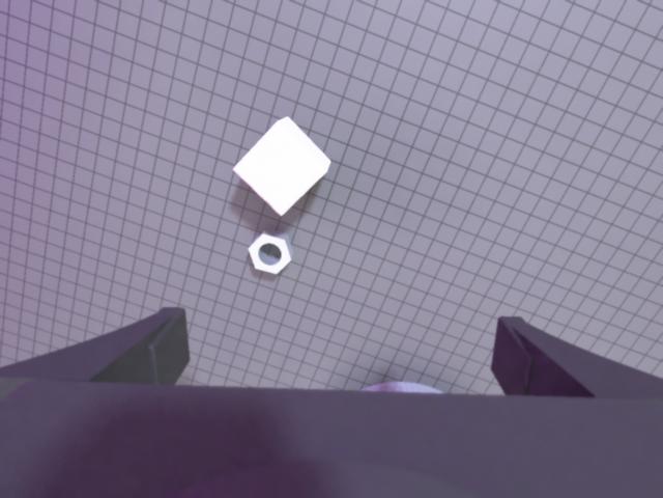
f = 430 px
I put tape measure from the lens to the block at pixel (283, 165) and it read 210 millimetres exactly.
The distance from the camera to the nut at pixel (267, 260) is 258 millimetres.
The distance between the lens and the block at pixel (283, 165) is 210 millimetres.
